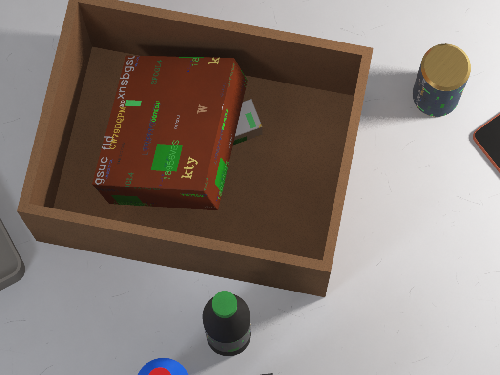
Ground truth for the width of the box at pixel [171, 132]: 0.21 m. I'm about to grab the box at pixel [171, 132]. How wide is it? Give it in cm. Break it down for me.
Actual size ≈ 21.0 cm, as given
No estimate is needed, so the answer is 21.0 cm.
